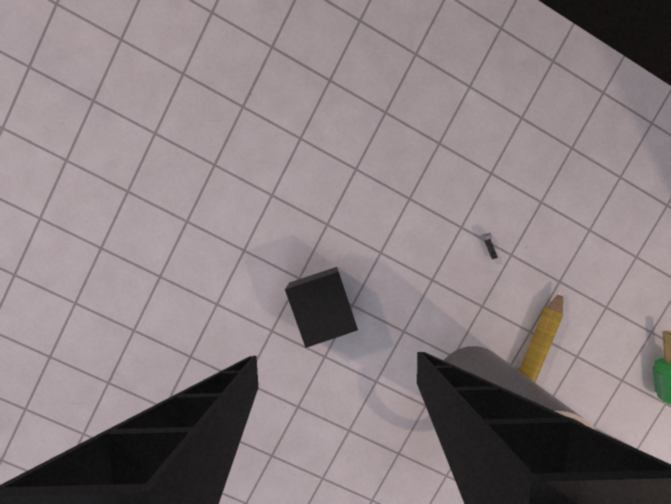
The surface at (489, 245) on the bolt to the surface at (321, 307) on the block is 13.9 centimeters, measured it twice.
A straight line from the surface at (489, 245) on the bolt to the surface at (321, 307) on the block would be 13.9 centimeters long.
